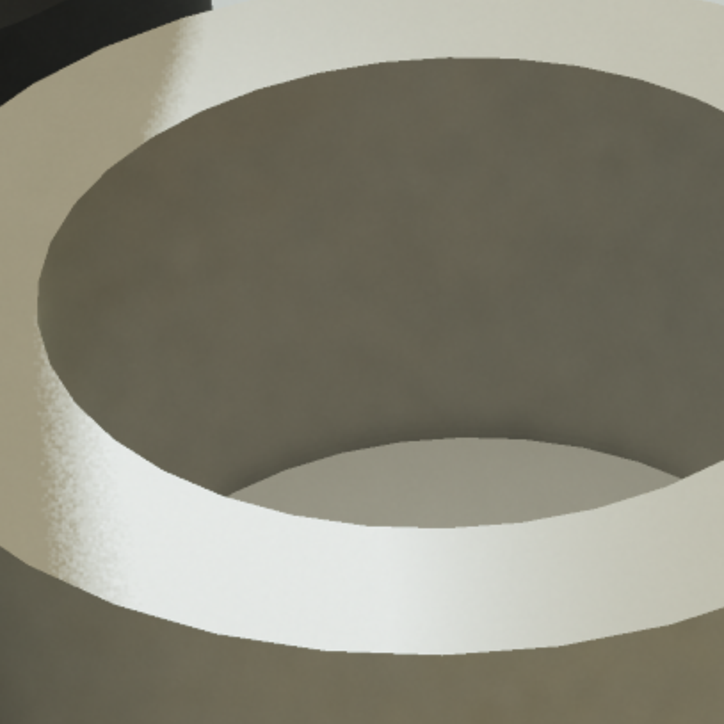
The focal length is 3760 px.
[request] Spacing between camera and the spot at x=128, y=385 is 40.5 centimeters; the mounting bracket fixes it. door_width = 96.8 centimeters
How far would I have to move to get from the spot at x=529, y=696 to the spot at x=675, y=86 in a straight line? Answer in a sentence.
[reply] The direct distance between the spot at x=529, y=696 and the spot at x=675, y=86 works out to 9.2 centimeters.
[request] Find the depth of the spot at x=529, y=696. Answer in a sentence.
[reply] Along the camera's viewing axis, the spot at x=529, y=696 is 32.8 centimeters out.
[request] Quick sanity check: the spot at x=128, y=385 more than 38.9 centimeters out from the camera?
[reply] yes
